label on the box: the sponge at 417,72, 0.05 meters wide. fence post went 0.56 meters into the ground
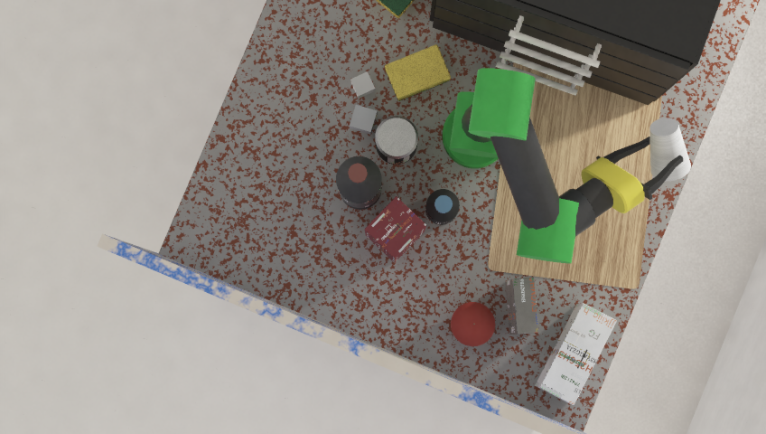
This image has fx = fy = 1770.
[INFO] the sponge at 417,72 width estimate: 0.05 meters.
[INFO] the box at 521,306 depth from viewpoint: 2.24 meters.
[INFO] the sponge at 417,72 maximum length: 0.08 meters.
